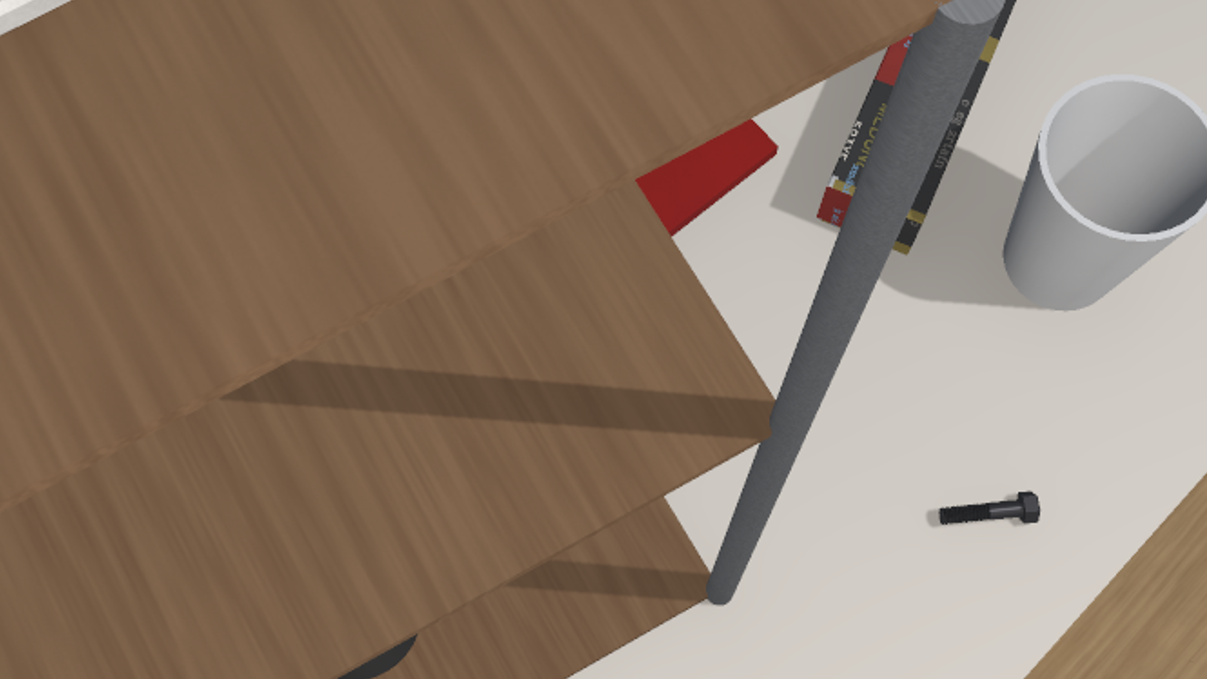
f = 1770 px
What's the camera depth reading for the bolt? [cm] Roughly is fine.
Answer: 78 cm.
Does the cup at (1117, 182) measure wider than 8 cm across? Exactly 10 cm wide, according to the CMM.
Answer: Yes.
